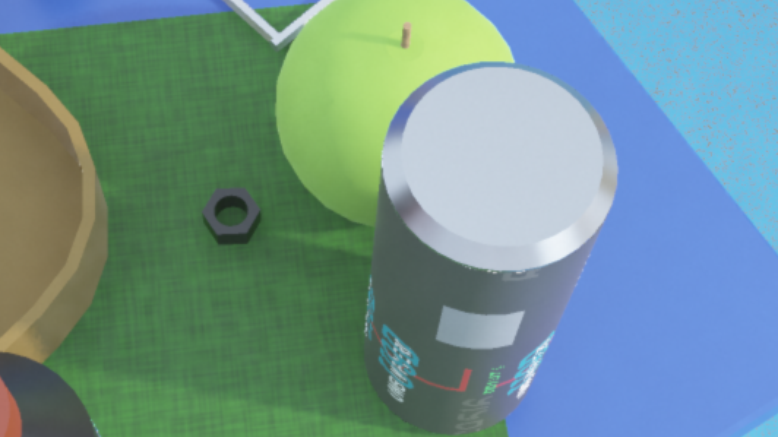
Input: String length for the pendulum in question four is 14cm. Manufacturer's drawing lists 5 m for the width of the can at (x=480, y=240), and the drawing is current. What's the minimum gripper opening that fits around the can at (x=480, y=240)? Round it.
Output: Roughly 5cm. The 5 m figure must have the wrong number or unit.
